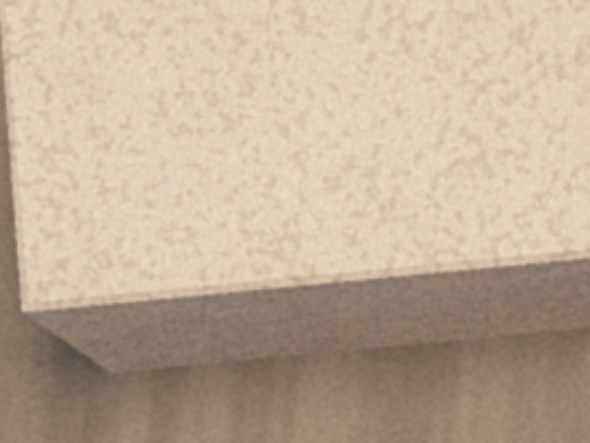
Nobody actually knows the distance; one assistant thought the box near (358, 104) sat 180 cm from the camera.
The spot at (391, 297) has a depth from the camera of 19.3 cm.
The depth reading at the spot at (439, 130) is 17.8 cm.
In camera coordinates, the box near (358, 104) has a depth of 17.9 cm.
